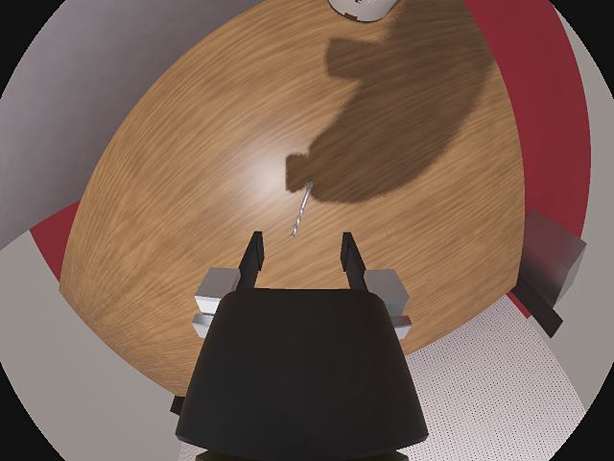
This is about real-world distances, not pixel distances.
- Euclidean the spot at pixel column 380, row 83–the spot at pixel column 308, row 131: 9.4cm.
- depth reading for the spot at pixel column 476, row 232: 24.4cm.
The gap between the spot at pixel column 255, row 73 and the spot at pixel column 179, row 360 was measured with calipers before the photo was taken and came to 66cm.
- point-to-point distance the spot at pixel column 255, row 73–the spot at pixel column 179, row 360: 66cm.
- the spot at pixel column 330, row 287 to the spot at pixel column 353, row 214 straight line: 11.7cm.
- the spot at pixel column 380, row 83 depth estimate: 18cm.
